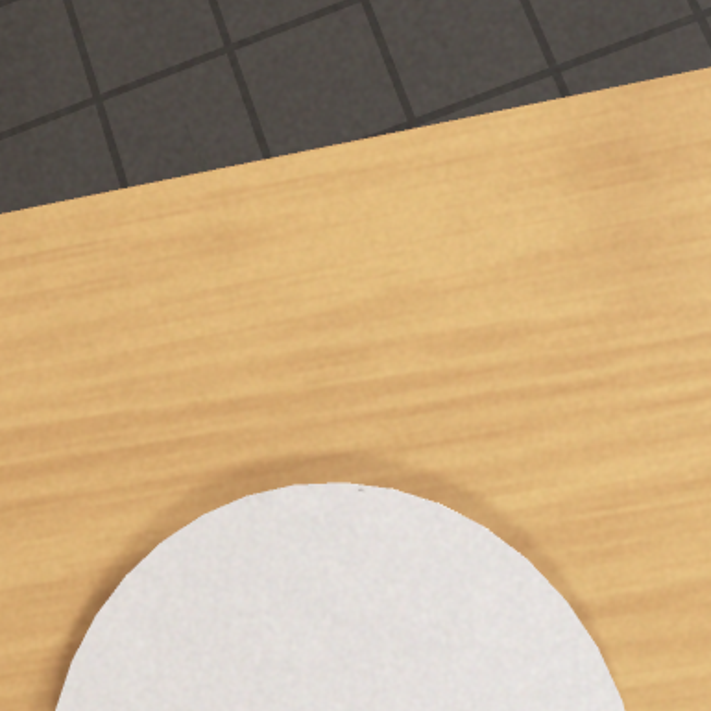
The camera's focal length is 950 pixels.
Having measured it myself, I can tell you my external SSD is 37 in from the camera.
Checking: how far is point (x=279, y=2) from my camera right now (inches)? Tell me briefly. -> Close to 8 in.
